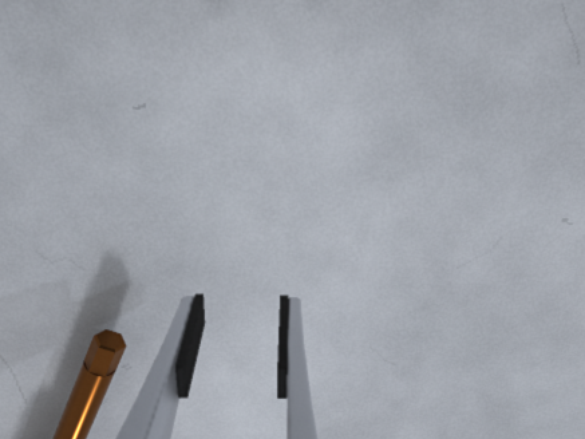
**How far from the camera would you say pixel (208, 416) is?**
19.3 cm

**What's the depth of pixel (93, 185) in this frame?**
15.4 cm

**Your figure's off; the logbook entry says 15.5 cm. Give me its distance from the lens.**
15.5 cm

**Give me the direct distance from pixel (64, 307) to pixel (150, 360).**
3.1 cm

